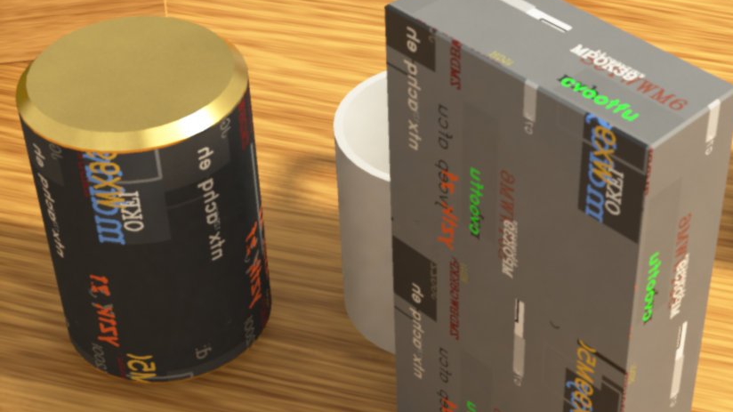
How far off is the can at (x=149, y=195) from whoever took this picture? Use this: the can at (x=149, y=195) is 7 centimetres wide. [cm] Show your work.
Real size = 7.0 cm (as stated)
Endpoints: (44, 223), (258, 174)
Size in pixels = sqrt((258 - 44)^2 + (223 - 174)^2) = 220 px
Focal length: about 1470 px
Distance = focal length * real size / size in pixels = 1470 * 7.0 / 220 = 46.8 cm
